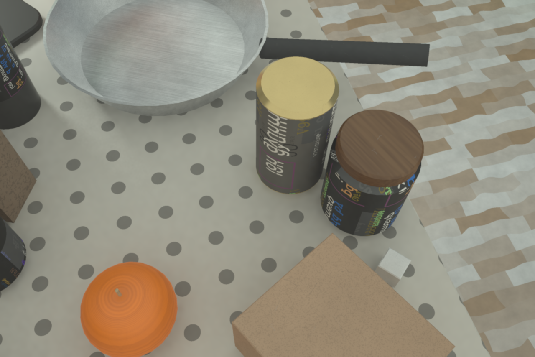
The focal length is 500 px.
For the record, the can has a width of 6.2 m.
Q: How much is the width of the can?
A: About 6.2 cm, going by the photo. Is 6.2 m a typo?
